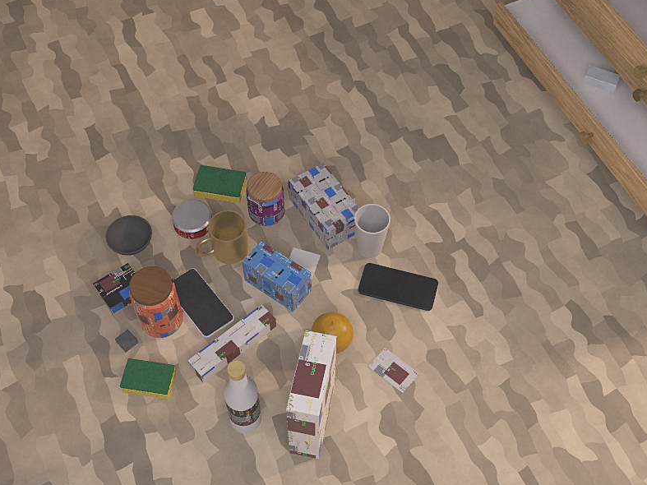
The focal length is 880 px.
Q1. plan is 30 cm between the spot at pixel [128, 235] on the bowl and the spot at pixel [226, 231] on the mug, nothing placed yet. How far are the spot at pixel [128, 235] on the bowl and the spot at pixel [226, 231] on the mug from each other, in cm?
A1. 21 cm

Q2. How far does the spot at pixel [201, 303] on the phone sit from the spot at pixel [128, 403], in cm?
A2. 25 cm

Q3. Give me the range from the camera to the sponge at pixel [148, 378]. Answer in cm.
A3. 170 cm

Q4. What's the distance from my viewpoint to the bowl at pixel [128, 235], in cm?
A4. 190 cm

